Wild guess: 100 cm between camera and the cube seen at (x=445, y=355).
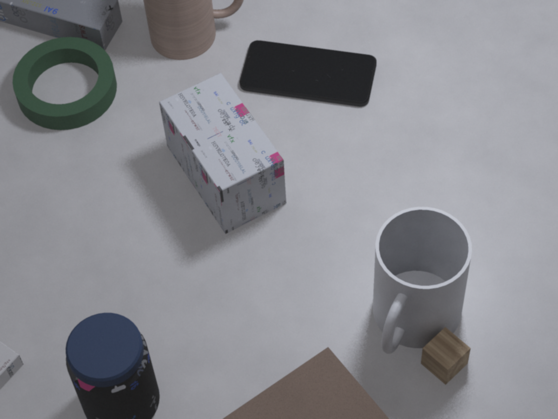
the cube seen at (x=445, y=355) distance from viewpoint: 119 cm
